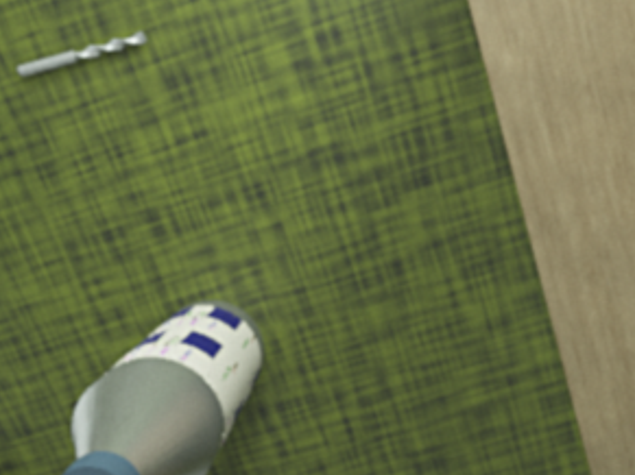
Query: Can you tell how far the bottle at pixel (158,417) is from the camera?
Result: Maybe 28.9 cm.
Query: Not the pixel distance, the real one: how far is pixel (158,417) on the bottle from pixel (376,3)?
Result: Estimated: 25.6 cm.
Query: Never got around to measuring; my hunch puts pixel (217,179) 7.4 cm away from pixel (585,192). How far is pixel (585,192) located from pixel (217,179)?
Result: The distance is about 89.9 cm.
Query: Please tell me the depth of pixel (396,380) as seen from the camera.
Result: Estimated at 43.3 cm.
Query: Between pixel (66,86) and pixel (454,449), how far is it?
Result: I'd say 32.7 cm.
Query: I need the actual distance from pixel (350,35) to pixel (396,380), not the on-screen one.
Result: I'd say 20.9 cm.
